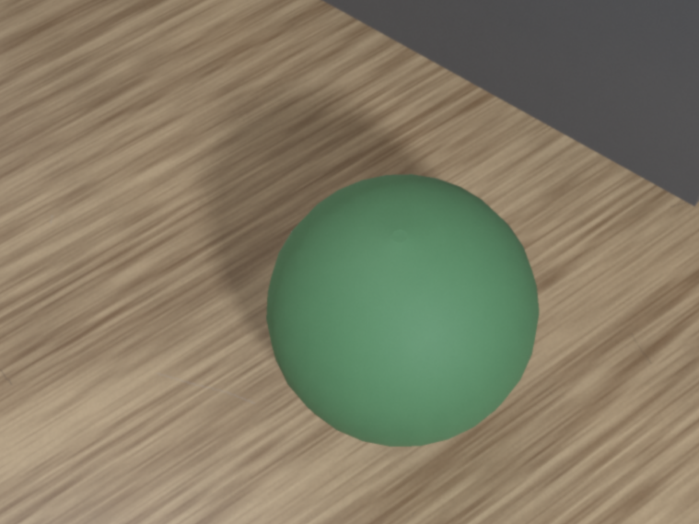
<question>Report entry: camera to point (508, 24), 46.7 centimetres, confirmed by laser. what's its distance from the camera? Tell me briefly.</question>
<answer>Along the camera's viewing axis, point (508, 24) is 46.7 centimetres out.</answer>
